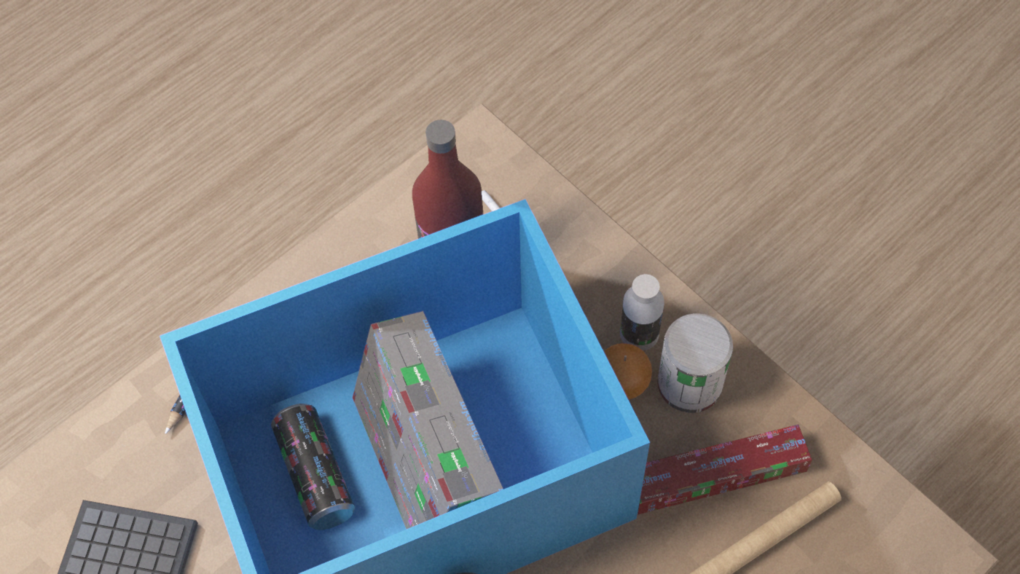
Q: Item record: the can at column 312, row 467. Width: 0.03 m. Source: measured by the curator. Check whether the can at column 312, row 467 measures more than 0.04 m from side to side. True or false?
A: False
